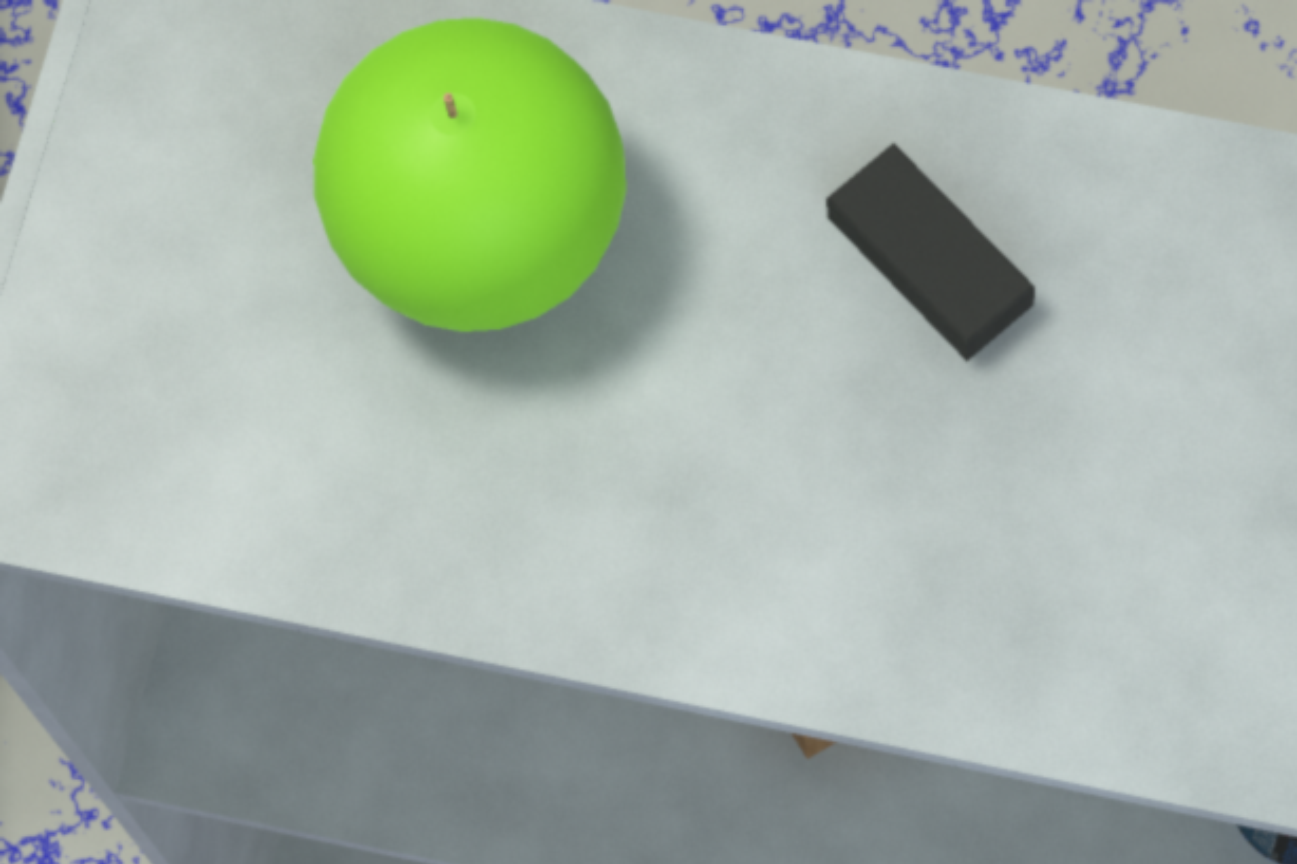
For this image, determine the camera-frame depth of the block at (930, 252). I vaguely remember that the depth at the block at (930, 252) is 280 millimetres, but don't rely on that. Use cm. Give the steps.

Physical size ≈ 2.8 cm
Edge pixels: (894, 287), (967, 216)
Size in the image = √((967 - 894)² + (287 - 216)²) = 102 px
Focal length ≈ 3970 px
Depth = focal length × physical size / size in the image = 3970 × 2.8 / 102 = 109.0 cm
